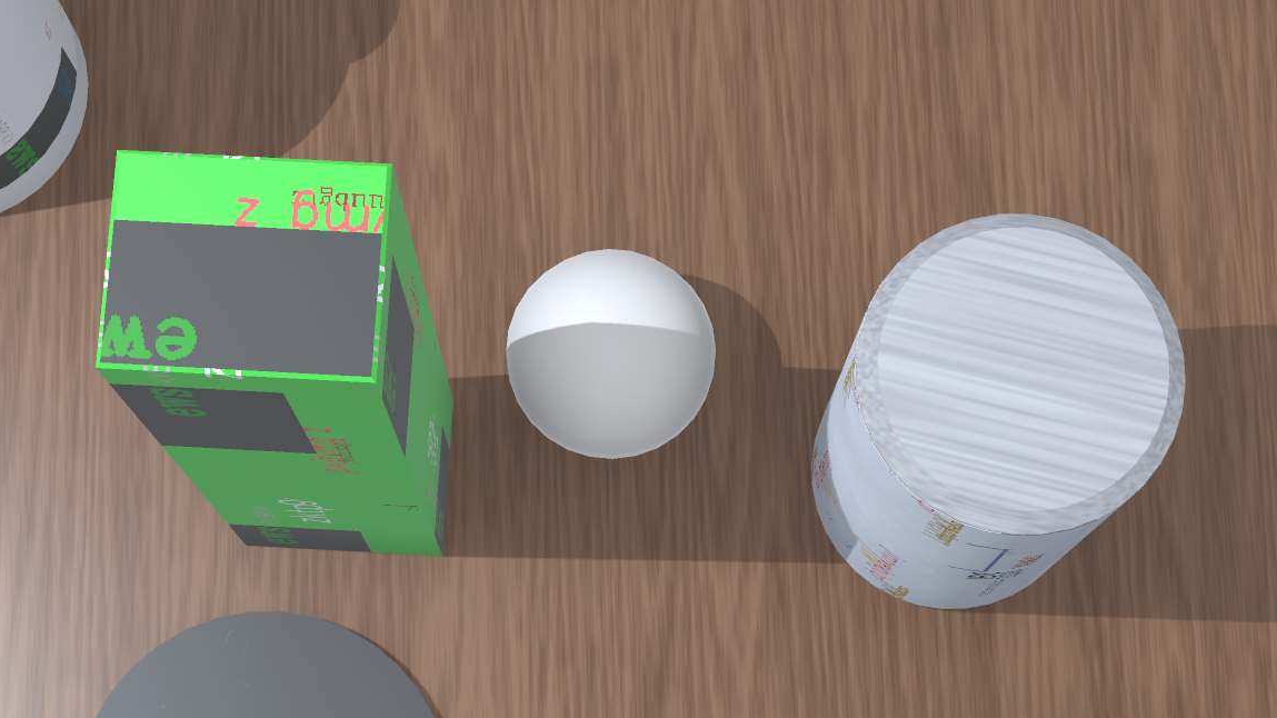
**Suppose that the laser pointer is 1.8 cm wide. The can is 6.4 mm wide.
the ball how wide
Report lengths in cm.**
Maybe 4.8 cm.

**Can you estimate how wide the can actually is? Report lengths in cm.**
About 6.4 cm, going by the photo. Is 6.4 mm a typo?

